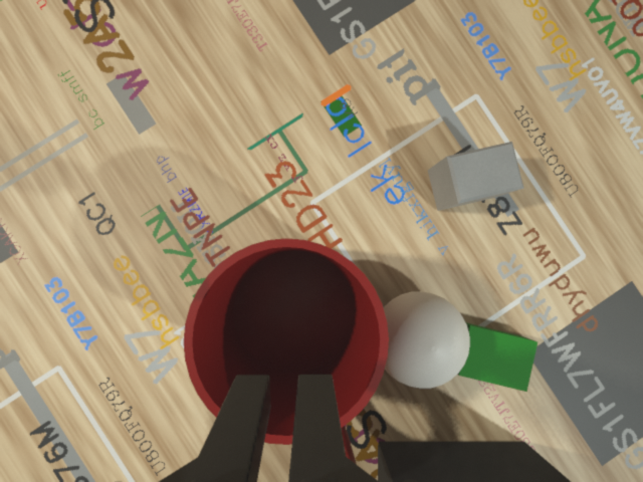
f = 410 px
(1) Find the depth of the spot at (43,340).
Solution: 21.3 cm
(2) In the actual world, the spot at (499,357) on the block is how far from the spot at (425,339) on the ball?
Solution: 5.8 cm
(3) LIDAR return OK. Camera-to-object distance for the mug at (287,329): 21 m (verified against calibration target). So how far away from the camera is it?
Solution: I think there's been a mix-up: it looks like 21.3 cm, not 21 m.
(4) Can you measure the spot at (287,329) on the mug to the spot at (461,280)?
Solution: 9.7 cm
